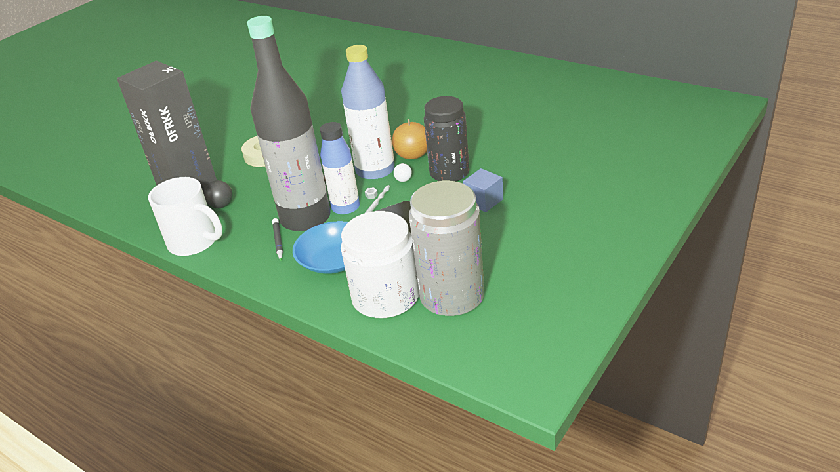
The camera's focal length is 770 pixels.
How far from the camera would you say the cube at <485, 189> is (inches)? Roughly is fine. 42 in
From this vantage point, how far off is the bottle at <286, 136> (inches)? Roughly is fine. 40 in
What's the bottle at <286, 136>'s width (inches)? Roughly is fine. 3 in
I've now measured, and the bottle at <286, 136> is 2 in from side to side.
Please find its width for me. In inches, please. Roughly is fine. 2 in
